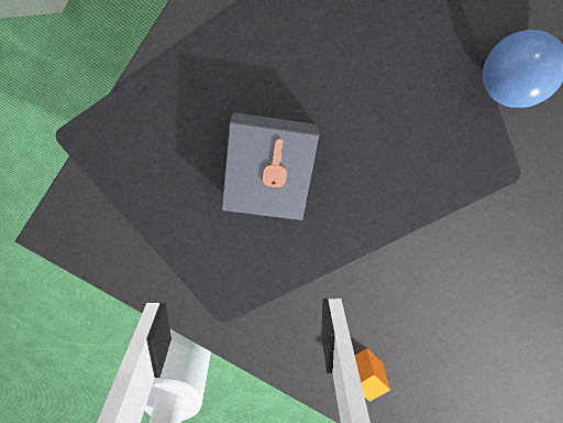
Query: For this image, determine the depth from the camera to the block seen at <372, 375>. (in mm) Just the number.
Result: 546
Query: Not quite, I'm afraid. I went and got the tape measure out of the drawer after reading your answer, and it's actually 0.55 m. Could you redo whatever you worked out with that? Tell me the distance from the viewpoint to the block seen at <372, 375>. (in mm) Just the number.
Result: 550
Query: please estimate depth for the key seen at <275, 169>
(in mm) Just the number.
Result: 413
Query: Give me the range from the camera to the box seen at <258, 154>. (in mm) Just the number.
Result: 409
